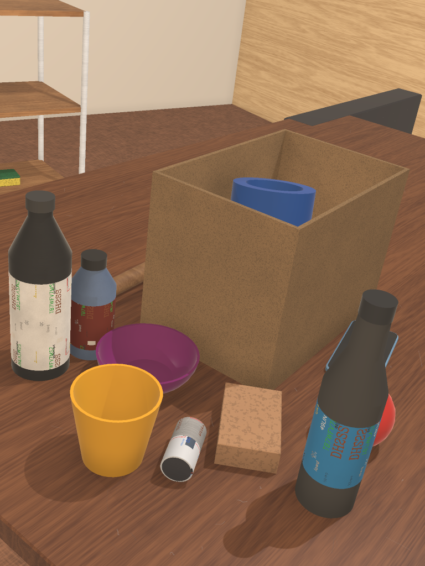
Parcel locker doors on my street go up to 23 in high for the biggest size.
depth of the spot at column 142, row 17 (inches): 176
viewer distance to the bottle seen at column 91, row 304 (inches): 31
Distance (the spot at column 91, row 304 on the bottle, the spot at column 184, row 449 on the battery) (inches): 8
